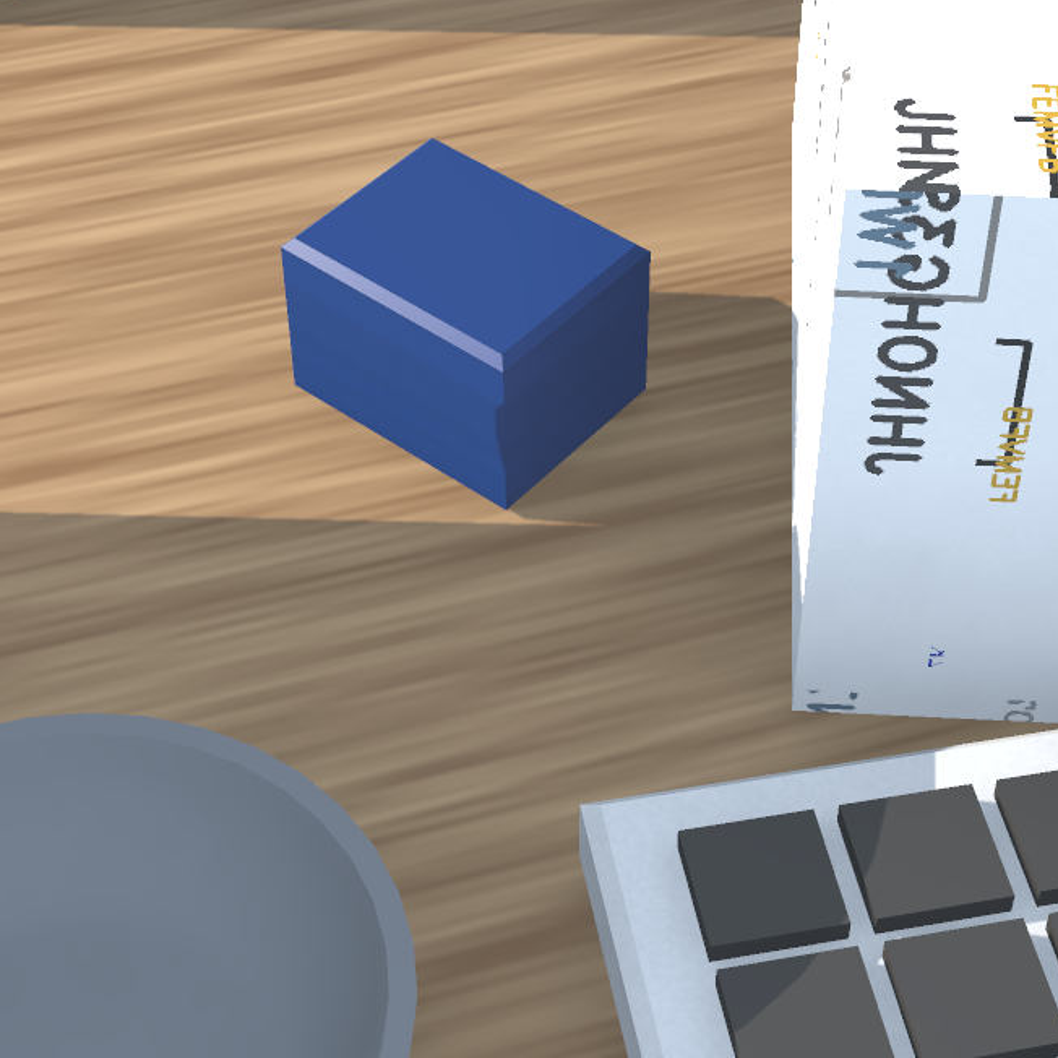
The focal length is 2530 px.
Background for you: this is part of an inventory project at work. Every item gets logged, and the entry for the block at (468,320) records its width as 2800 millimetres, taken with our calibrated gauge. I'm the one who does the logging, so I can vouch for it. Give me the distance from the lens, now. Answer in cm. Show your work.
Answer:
2800 millimetres can't be right, so I'll go by the picture.
Physical span: about 5.0 cm
Opposite edges: (314, 224), (622, 407)
Span in the image = sqrt((622 - 314)^2 + (407 - 224)^2) = 358 px
Distance = focal length * physical span / span in the image = 2530 * 5.0 / 358 = 35.3 cm
